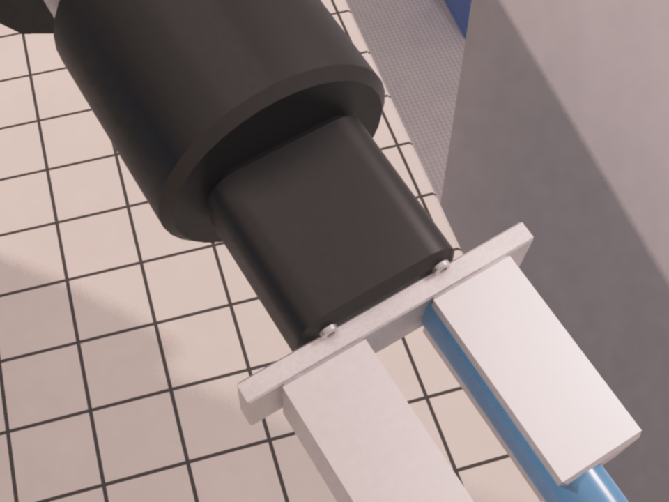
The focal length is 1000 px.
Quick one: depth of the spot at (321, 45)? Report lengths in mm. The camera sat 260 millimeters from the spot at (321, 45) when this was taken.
260 millimeters
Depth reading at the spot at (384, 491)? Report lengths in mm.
approx. 232 millimeters
